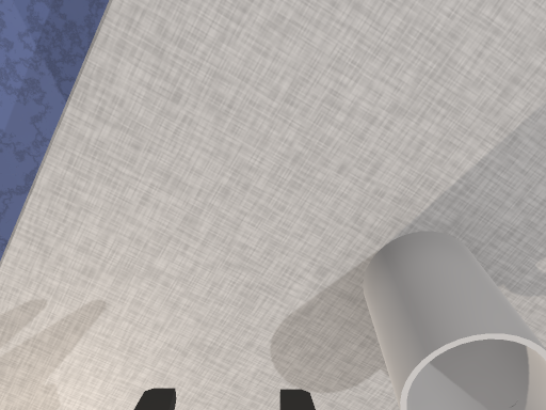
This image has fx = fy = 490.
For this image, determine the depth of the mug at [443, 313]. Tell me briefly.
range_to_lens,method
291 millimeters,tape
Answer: Using the given value, 291 millimeters.
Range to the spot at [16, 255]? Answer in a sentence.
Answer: The camera is 387 millimeters from the spot at [16, 255].
